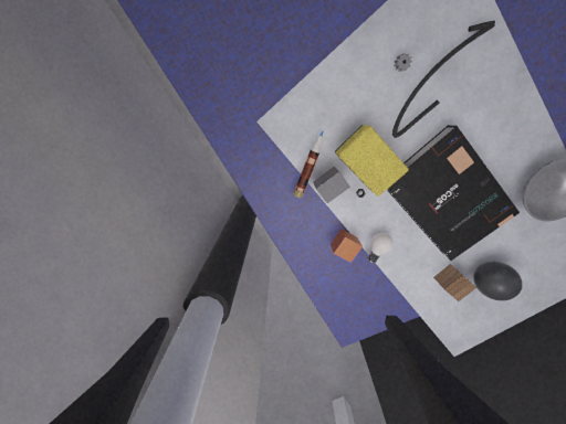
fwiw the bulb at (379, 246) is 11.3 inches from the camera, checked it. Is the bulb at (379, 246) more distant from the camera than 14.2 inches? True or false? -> false
